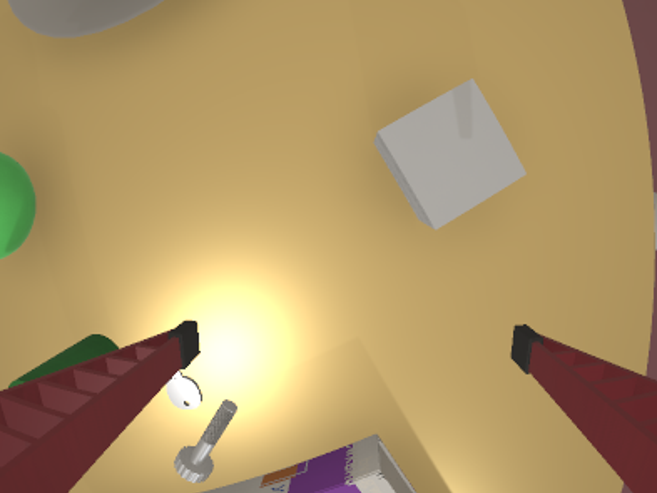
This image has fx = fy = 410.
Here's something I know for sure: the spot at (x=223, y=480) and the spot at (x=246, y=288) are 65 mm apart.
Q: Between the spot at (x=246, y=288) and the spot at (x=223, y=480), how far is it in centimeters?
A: 6.5 cm
